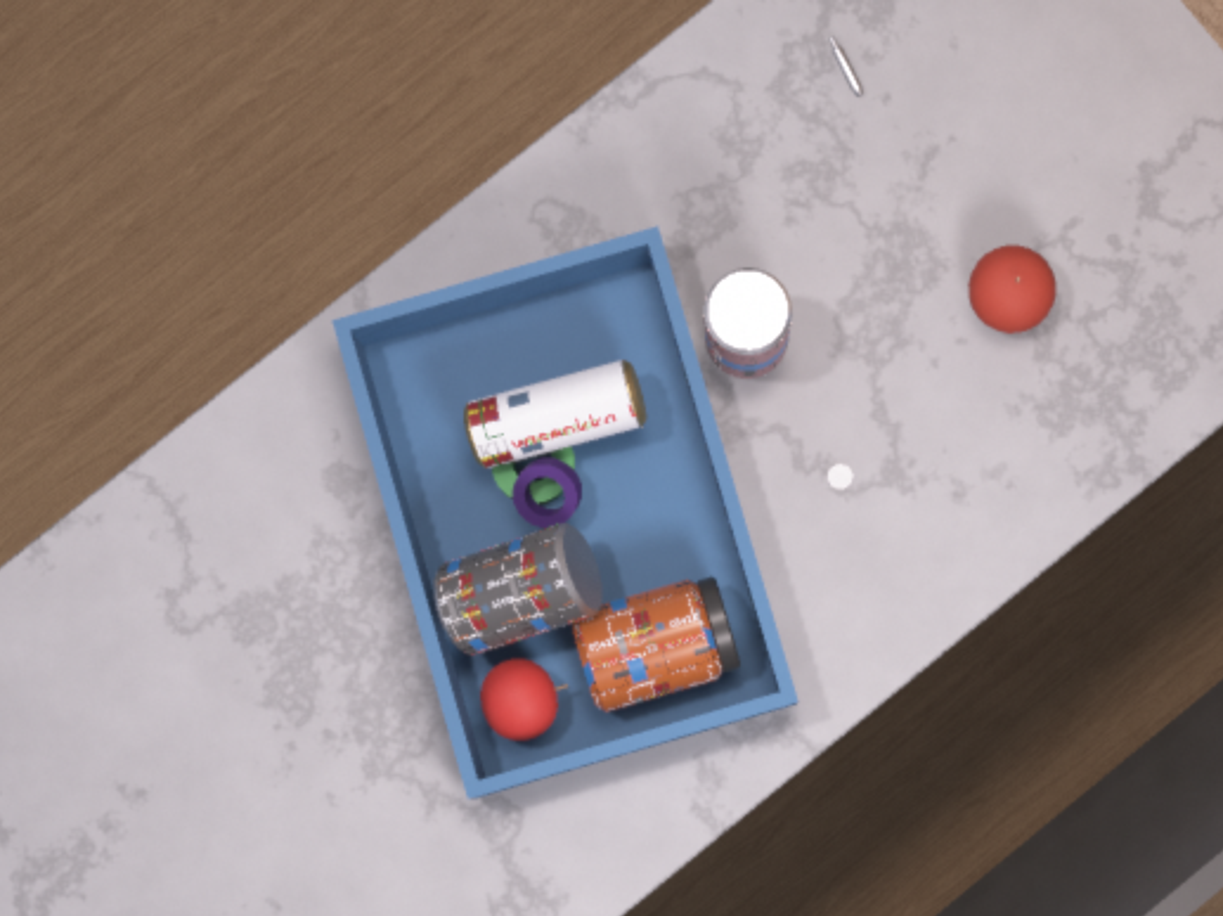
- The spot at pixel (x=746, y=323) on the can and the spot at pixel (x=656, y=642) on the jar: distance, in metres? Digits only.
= 0.25
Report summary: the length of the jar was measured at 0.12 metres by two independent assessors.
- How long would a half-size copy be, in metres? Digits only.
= 0.06
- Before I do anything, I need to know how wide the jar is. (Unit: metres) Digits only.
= 0.08
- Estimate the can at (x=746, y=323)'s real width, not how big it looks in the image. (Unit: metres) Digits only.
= 0.06
